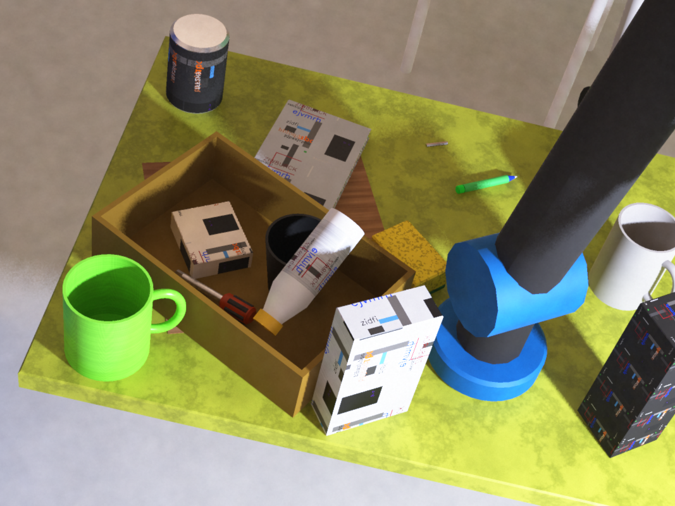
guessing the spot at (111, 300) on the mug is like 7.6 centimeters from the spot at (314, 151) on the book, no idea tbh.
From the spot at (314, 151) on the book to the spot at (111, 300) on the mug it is 35.3 centimeters.
